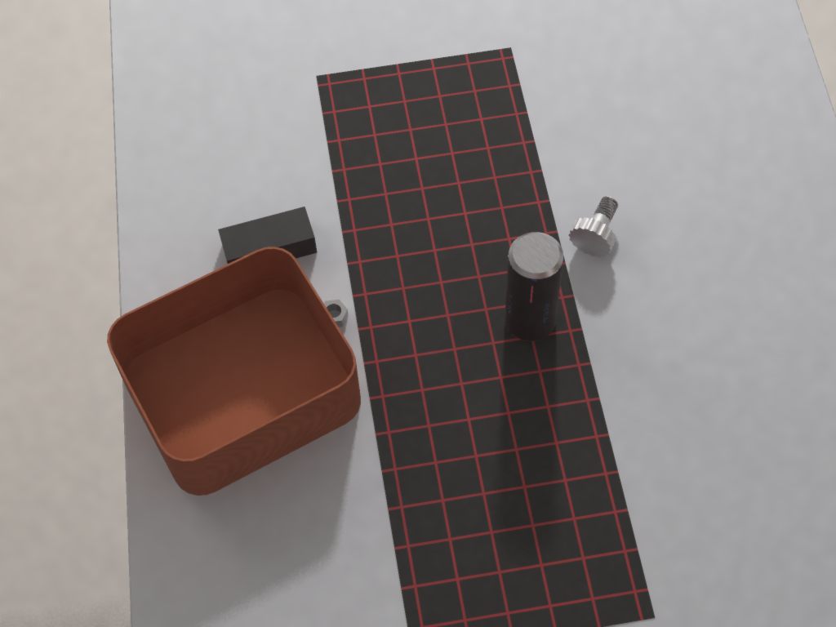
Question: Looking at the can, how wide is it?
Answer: 0.05 m

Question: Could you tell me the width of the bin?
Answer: 0.22 m

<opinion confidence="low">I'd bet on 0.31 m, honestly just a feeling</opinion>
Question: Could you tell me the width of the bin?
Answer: 0.22 m

